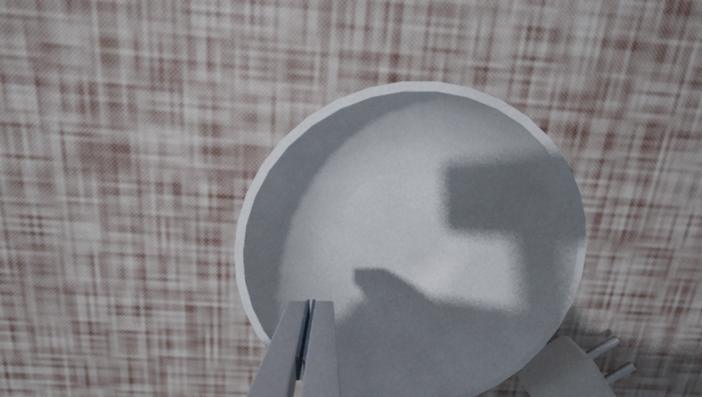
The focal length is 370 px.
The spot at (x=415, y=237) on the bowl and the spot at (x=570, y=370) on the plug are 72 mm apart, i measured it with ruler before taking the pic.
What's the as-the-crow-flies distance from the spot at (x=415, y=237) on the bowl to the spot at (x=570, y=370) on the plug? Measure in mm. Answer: 72 mm
